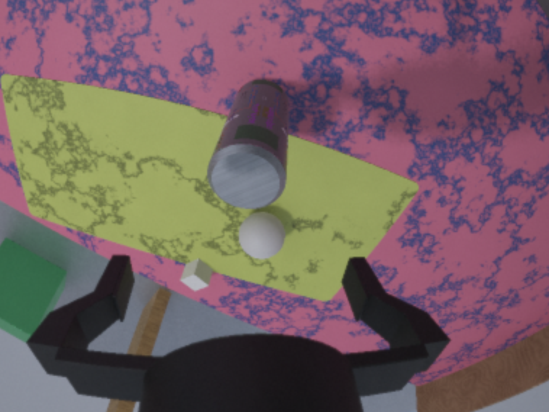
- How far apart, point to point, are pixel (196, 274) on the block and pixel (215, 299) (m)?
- Just about 0.117 meters.
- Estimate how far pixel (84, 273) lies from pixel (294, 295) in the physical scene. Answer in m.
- Close to 2.337 meters.
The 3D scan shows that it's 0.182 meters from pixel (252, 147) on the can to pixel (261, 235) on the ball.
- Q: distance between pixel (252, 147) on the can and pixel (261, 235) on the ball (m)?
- No need to estimate: it's 0.182 meters.
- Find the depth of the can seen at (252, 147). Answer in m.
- Depth: 0.197 meters.
